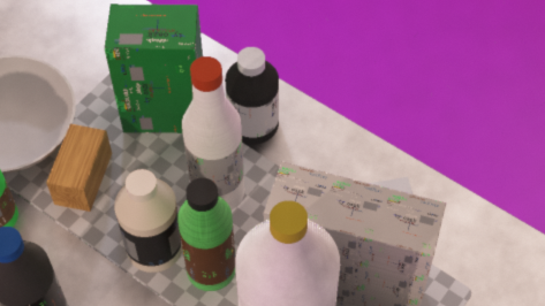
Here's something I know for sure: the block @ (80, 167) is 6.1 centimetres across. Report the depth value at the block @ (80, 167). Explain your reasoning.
True size ≈ 6.1 cm (given)
Edges: (56, 158), (103, 175)
Apparent size = sqrt((103 - 56)^2 + (175 - 158)^2) = 50 px
Focal length ≈ 1040 px
Distance from the camera = focal length * true size / apparent size = 1040 * 6.1 / 50 = 126.9 cm
